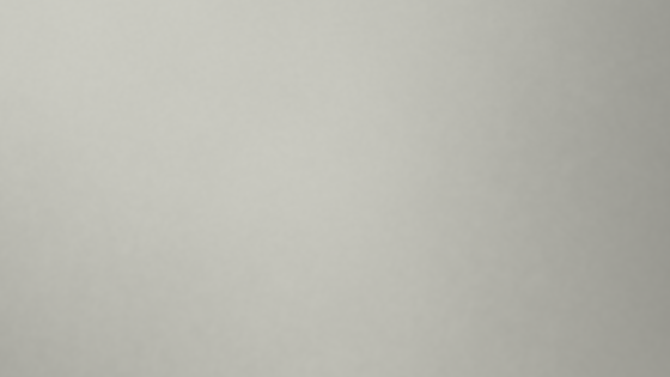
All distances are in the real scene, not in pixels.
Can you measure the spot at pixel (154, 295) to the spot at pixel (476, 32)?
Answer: Around 5.2 centimetres, point to point.
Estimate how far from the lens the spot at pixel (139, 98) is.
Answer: Roughly 17.6 centimetres from the viewpoint.
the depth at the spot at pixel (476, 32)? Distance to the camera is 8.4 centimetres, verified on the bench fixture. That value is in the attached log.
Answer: You said it's 8.4 centimetres.
